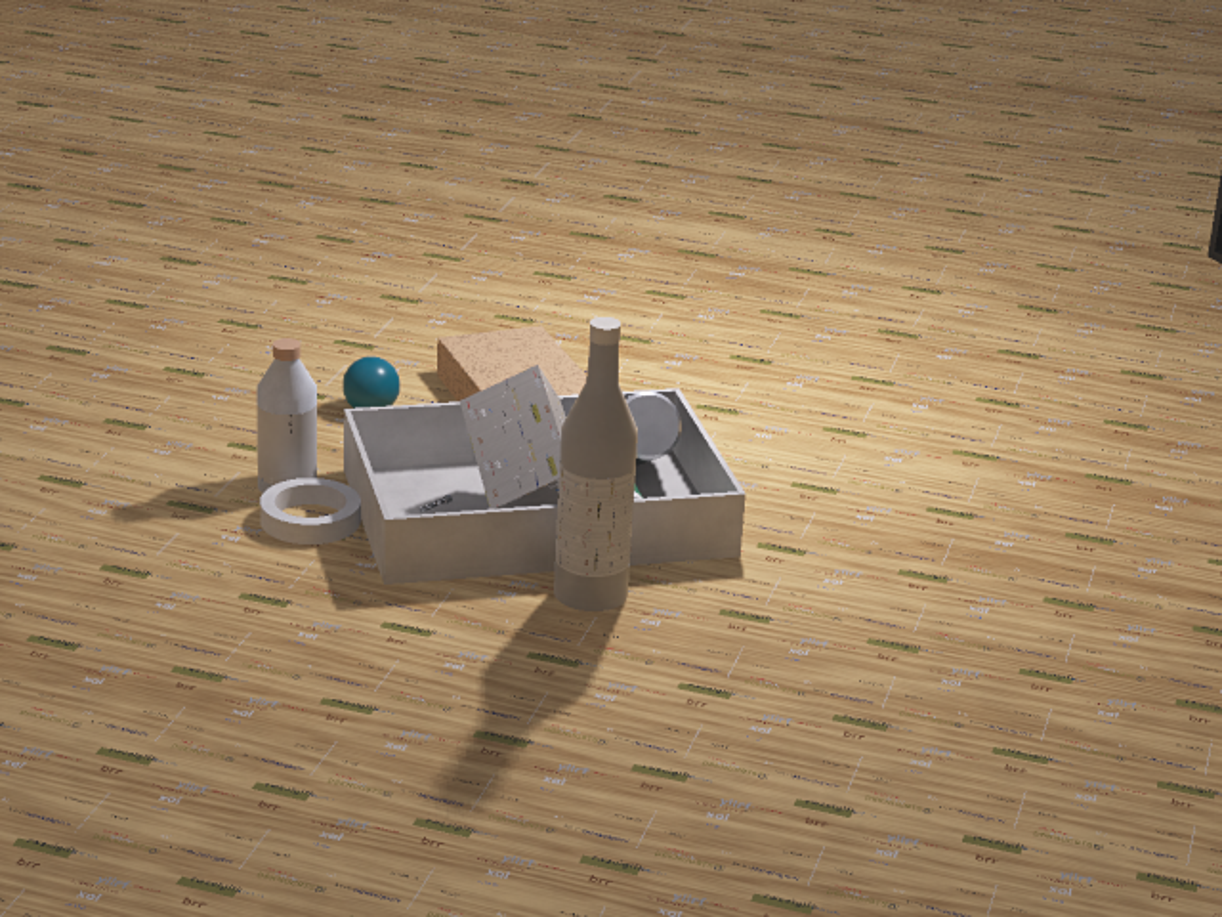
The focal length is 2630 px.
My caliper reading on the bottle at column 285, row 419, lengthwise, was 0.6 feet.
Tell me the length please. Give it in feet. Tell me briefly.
0.6 feet, as you mentioned.

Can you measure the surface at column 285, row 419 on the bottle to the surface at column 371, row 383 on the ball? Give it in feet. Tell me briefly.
Straight line: 0.8 feet.

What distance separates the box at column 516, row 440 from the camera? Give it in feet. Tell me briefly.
Depth: 10.7 feet.

